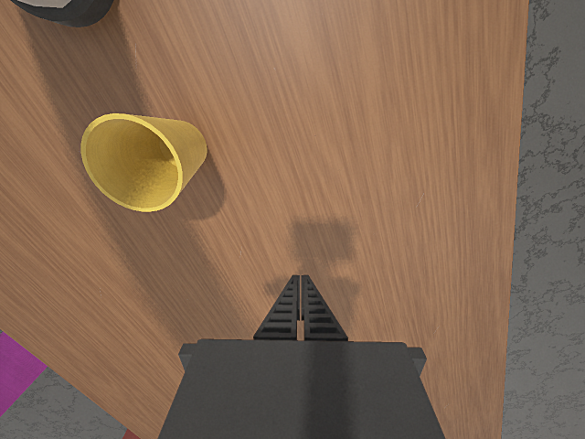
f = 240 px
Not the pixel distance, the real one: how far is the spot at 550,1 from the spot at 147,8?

1.158m

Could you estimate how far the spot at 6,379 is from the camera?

1.281m

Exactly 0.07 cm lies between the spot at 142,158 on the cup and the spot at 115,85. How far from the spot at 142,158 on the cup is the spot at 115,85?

Roughly 0.07m. The 0.07 cm figure must have the wrong number or unit.

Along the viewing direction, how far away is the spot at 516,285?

1.225m

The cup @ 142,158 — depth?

0.209m

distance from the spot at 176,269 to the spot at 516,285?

1.605m

